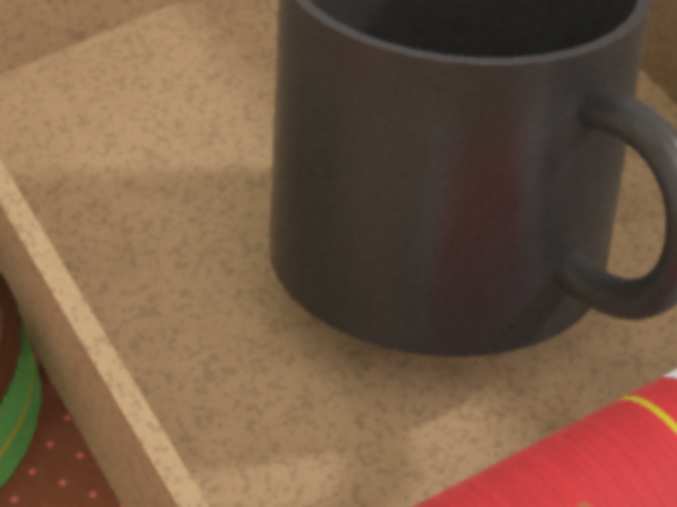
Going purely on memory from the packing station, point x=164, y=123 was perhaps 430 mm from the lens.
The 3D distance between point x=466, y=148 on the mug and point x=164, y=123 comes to 148 mm.
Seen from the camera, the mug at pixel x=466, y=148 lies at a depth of 414 mm.
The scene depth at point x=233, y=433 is 468 mm.
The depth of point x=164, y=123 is 538 mm.
